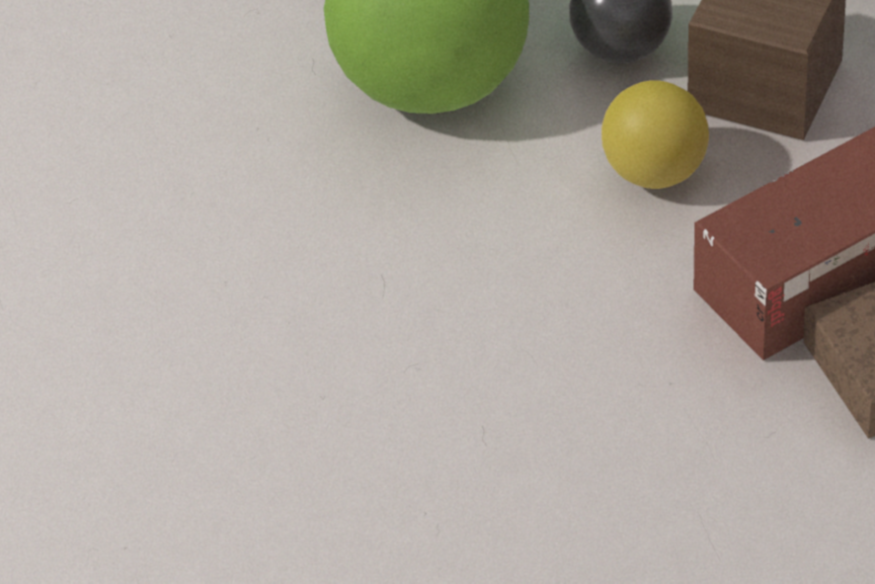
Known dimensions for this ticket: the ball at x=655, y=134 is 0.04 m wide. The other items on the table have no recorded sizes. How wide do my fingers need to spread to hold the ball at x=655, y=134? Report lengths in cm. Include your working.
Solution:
Actual size = 4.0 cm (from the question)
So the width is 4.0 cm.
